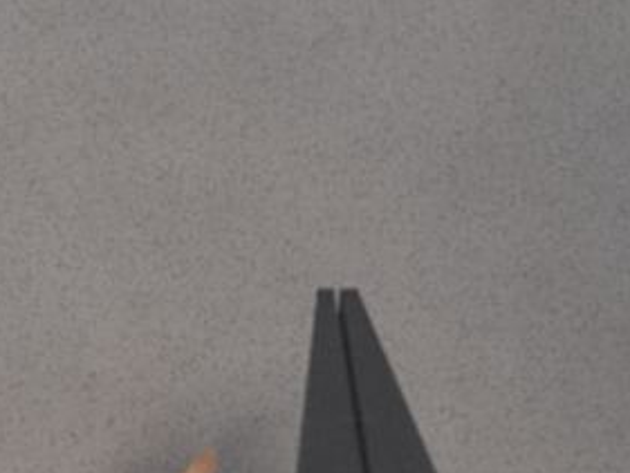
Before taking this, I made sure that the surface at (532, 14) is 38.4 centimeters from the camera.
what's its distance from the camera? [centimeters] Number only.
38.4

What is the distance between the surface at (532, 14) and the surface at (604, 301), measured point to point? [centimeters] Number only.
15.6

